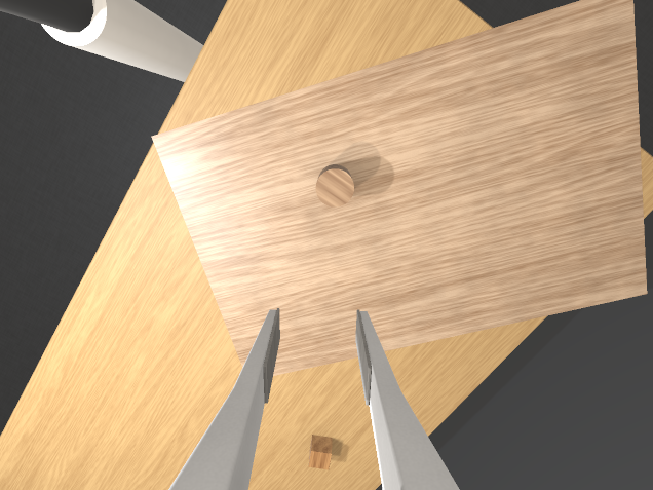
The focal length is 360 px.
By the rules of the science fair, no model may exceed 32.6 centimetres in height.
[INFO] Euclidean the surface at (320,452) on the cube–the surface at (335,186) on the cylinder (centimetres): 43.8
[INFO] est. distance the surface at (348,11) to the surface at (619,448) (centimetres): 66.8
